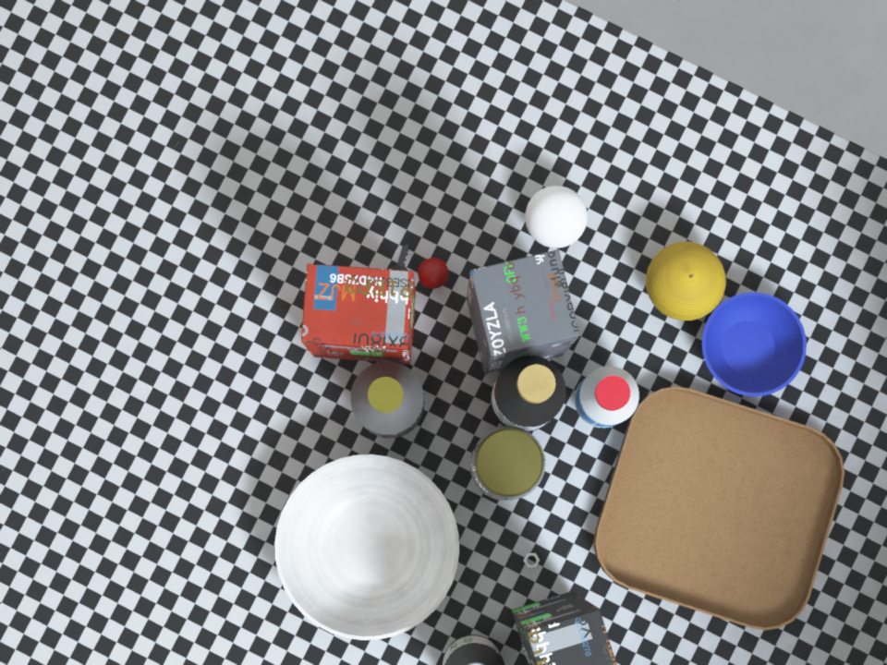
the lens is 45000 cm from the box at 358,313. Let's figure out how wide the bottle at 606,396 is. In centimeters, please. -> roughly 6 cm
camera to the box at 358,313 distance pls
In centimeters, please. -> About 150 cm, going by the photo. Is 45000 cm a typo?
